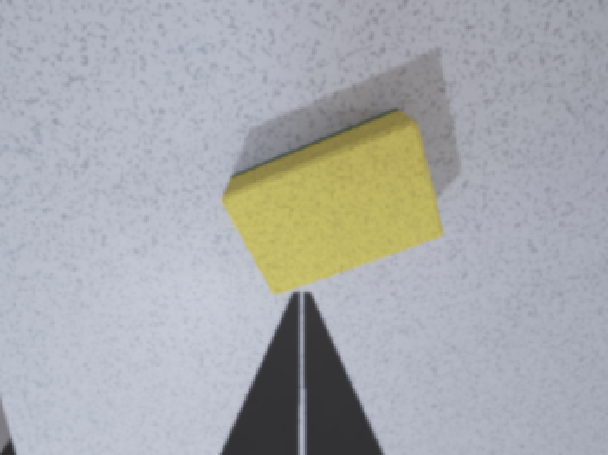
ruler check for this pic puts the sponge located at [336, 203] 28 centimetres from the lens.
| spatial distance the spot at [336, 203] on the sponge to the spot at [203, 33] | 14.6 centimetres. |
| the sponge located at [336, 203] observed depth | 28 centimetres. |
